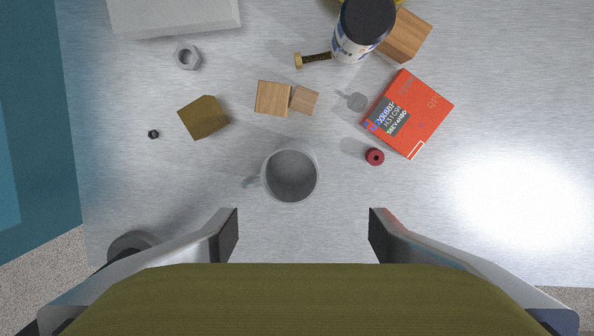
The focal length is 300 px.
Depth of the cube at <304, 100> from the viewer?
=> 0.396 metres
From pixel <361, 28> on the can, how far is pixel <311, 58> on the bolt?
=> 0.127 metres
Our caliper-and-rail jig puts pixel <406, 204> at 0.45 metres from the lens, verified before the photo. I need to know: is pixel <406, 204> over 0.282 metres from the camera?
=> Yes
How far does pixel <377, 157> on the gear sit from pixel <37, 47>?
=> 0.653 metres
